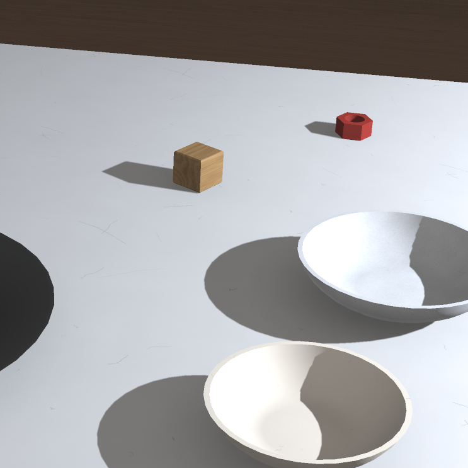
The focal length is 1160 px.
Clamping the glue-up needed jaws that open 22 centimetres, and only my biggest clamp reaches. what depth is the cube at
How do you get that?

True size ≈ 3.7 cm
Opposite edges: (173, 165), (222, 168)
Apparent size = √((222 − 173)² + (168 − 165)²) = 49 px
Distance = focal length × true size / apparent size = 1160 × 3.7 / 49 = 87.6 cm
